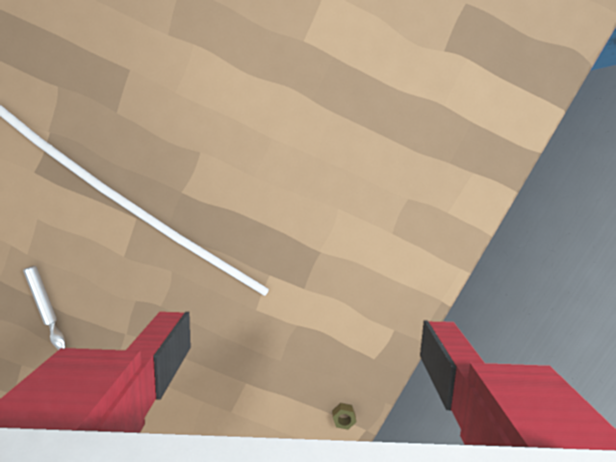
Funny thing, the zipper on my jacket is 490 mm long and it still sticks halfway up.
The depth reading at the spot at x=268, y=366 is 239 mm.
